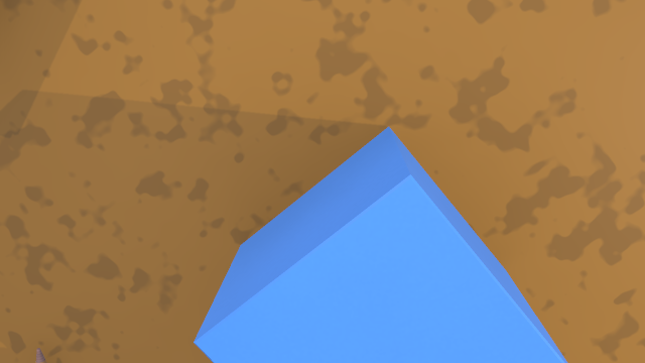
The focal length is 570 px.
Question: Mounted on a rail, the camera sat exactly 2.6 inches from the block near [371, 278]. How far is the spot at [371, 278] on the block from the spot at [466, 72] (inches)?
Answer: 1.7 inches.

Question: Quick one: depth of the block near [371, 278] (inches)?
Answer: 2.6 inches.

